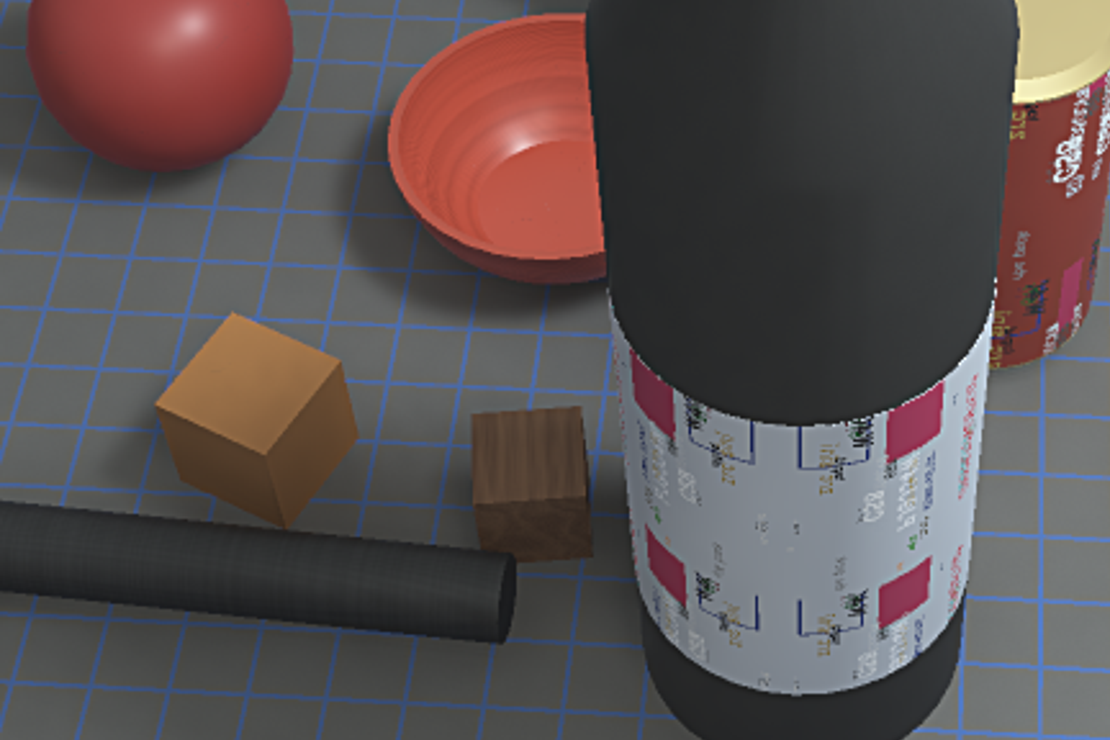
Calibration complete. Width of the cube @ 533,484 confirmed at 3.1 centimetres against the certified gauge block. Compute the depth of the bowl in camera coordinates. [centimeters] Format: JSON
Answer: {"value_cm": 81.2}
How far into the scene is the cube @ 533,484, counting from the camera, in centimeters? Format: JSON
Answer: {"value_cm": 70.6}
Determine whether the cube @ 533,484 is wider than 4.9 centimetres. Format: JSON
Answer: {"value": false}
